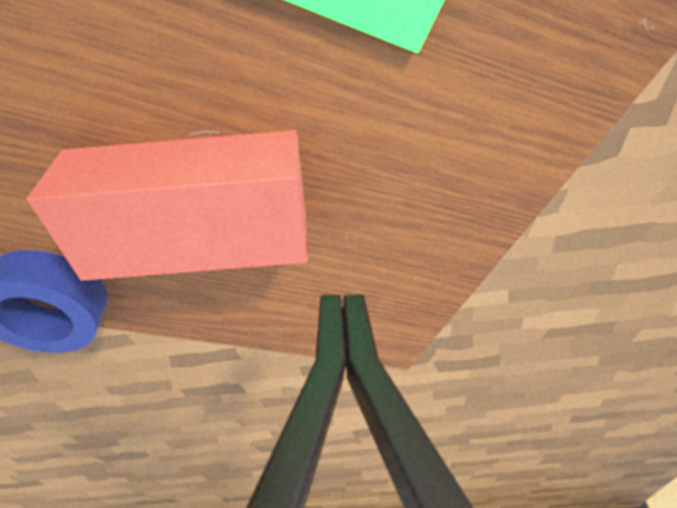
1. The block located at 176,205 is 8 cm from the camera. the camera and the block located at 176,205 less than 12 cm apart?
yes
